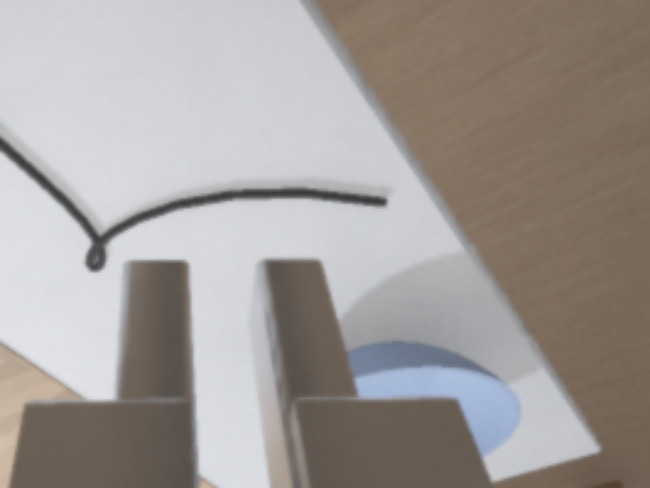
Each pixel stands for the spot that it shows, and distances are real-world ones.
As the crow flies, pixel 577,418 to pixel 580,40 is 1.135 m.
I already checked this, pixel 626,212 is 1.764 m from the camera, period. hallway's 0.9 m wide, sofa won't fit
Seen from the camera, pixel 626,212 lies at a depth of 1.764 m.
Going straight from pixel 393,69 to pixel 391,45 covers 0.058 m.
